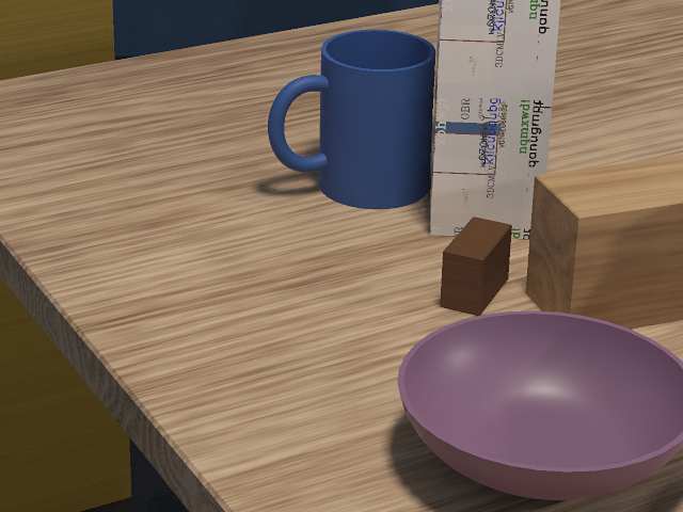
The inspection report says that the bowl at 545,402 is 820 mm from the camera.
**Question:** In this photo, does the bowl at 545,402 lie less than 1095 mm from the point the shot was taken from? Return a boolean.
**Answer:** true

